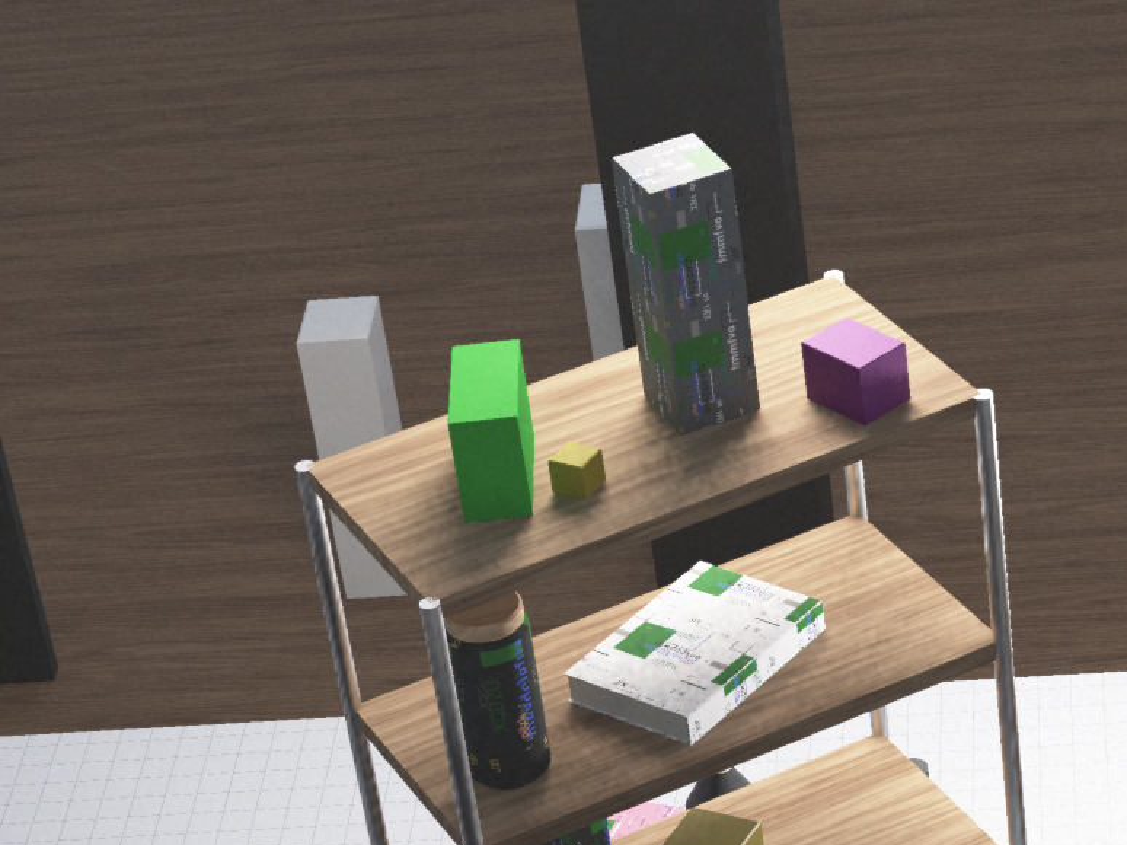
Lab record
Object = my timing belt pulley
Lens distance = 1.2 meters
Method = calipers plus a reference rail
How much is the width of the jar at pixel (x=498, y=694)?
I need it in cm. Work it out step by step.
Distance from the camera ≈ 296.5 cm
Opposite edges: (457, 700), (539, 685)
Size in pixels = sqrt((539 - 457)^2 + (700 - 685)^2) = 83 px
Focal length ≈ 3930 px
Actual size = distance from the camera * size in pixels / focal length = 296.5 * 83 / 3930 = 6.3 cm
